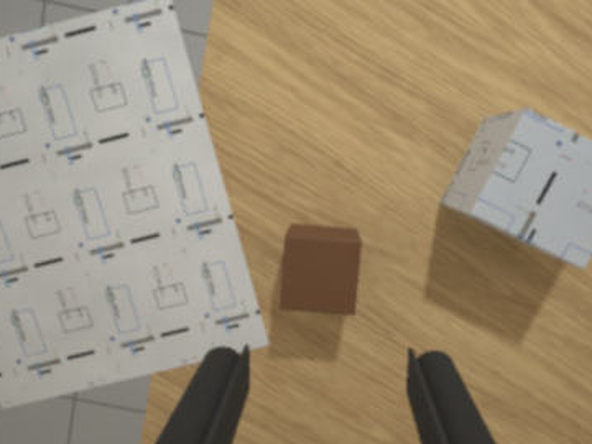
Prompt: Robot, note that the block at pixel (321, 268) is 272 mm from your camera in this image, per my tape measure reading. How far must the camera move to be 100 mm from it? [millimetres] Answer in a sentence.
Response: It works out to 172 mm.

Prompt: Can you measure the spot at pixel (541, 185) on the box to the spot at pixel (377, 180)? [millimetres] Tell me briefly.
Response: 114 mm

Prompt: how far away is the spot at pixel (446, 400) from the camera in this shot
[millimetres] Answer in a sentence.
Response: The camera is 124 mm from the spot at pixel (446, 400).

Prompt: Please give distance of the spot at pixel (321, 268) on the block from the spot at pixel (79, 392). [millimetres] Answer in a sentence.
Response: It comes to 234 mm.

